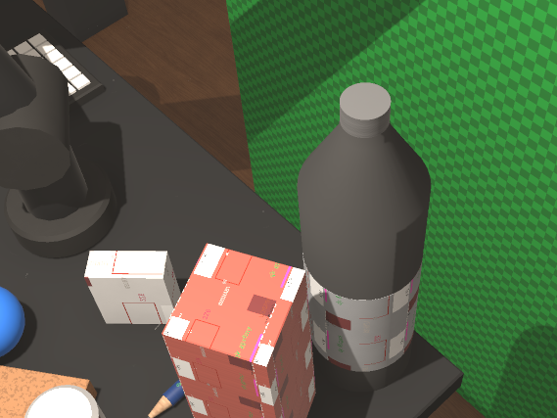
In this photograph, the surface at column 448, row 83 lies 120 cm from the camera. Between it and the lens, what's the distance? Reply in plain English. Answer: Seen from the camera, the surface at column 448, row 83 lies at a depth of 120 cm.
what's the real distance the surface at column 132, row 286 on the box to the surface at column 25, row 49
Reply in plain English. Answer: Straight-line distance, the surface at column 132, row 286 on the box to the surface at column 25, row 49: 45.8 cm.
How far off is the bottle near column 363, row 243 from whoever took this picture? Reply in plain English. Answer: Seen from the camera, the bottle near column 363, row 243 lies at a depth of 61.3 cm.
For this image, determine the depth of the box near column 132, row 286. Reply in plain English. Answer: The camera is separated from the box near column 132, row 286 by 82 cm.
